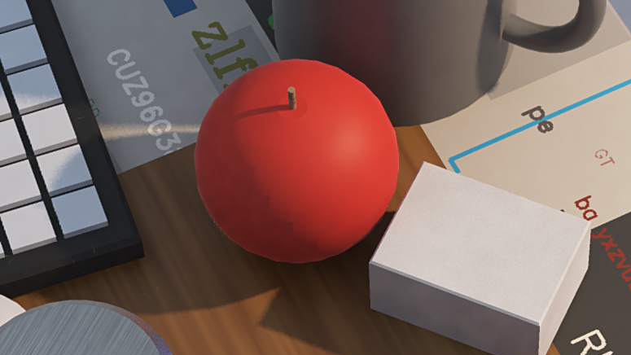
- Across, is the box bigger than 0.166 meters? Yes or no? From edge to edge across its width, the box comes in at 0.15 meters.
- no
